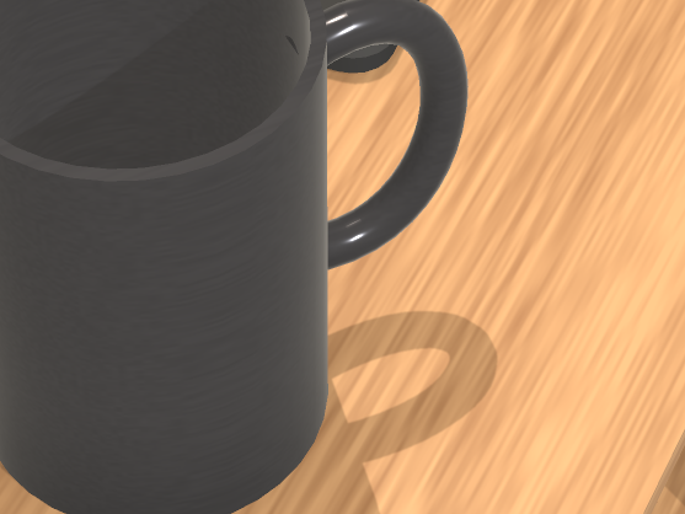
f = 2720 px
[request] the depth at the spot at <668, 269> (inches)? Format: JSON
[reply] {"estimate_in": 23.9}
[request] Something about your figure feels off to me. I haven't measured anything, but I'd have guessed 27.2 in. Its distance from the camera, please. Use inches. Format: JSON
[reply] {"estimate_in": 23.9}
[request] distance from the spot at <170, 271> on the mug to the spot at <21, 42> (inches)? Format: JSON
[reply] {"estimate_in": 2.7}
